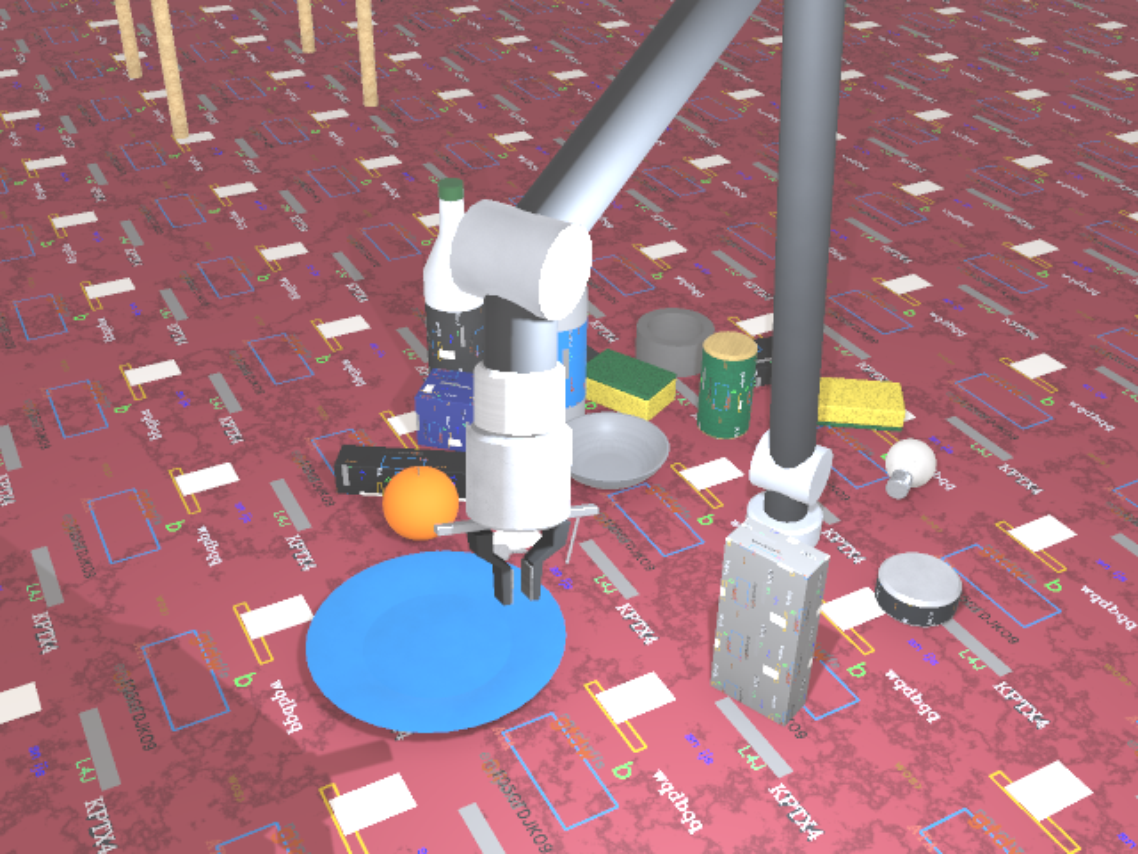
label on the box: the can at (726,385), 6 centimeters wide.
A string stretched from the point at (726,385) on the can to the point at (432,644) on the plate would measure 48 centimeters.
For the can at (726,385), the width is 6 centimeters.
